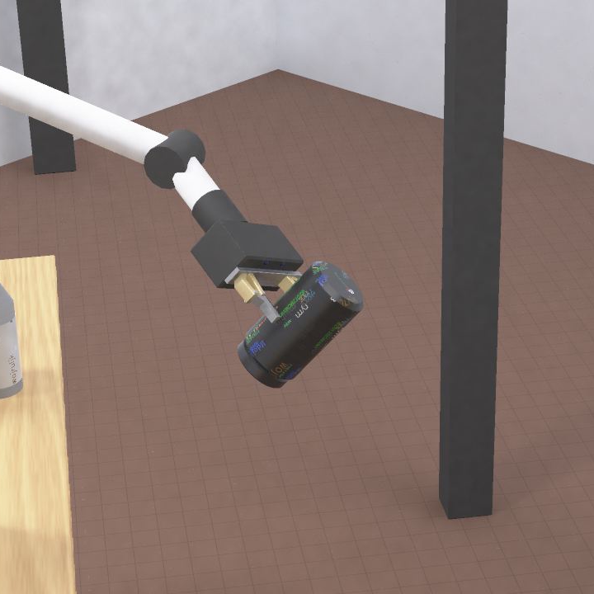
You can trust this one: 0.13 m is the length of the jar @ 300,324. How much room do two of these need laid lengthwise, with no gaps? 0.26 m
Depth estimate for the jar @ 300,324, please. 1.55 m
